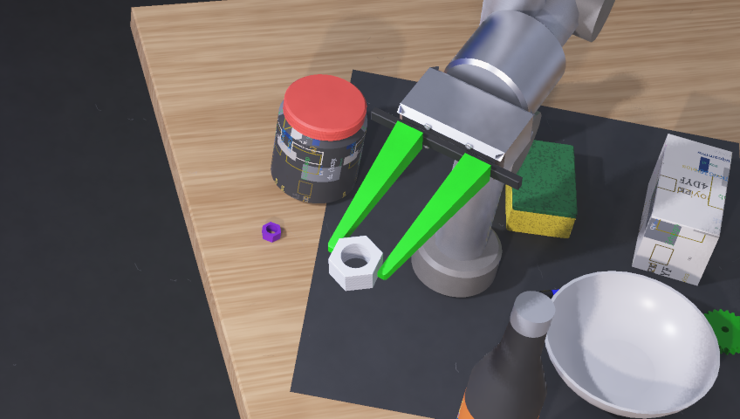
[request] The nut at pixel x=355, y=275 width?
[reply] about 3.6 cm
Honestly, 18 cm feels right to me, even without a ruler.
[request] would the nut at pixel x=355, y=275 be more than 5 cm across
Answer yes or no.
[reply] no
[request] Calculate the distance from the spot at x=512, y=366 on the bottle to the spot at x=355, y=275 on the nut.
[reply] about 18 cm
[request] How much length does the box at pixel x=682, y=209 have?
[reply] about 13.5 cm
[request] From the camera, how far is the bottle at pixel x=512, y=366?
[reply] about 120.5 cm
